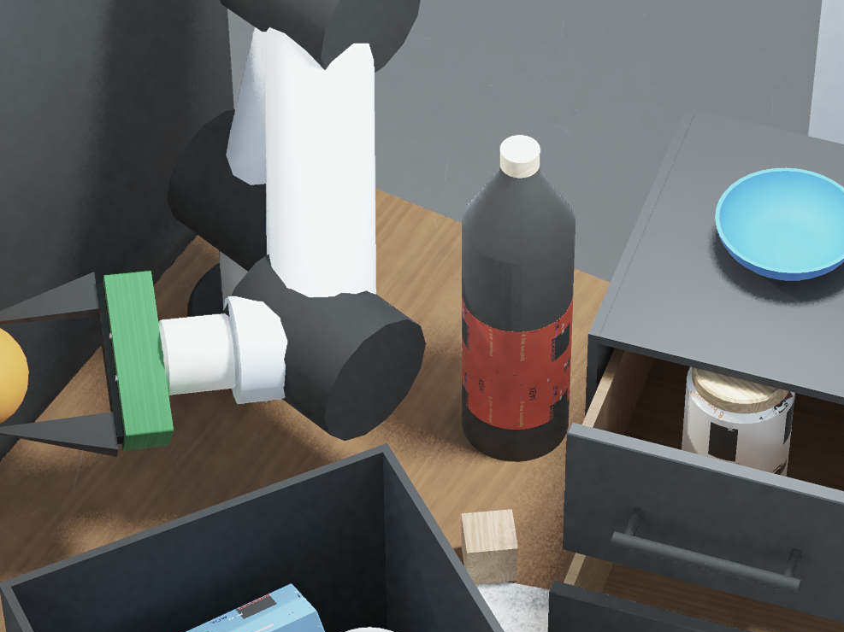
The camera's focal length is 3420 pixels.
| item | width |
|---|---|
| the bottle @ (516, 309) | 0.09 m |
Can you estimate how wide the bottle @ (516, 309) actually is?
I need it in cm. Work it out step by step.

True size = 9.0 cm (given)
Answer: 9.0 cm
